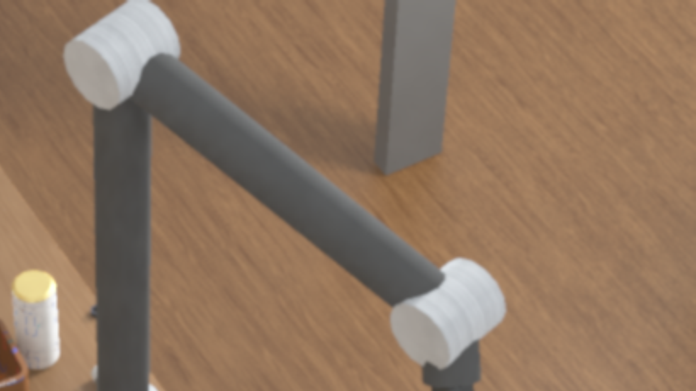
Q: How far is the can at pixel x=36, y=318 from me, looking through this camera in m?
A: 3.39 m
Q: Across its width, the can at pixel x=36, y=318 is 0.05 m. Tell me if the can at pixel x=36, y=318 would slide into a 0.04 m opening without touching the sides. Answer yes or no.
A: No
